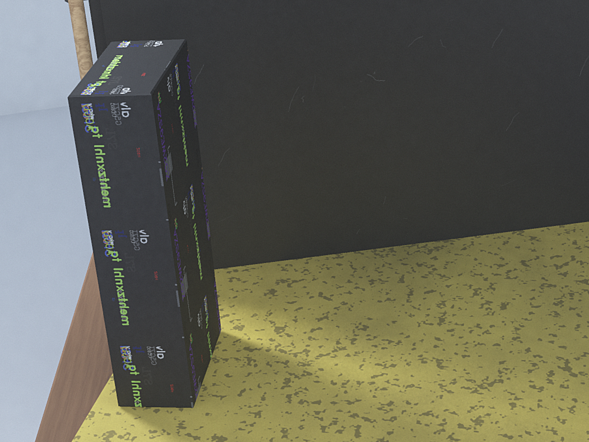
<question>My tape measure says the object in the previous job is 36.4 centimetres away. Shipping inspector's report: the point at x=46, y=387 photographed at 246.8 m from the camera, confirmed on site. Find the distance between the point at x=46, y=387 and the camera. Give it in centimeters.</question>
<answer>About 246.8 centimetres, going by the photo. Is 246.8 m a typo?</answer>
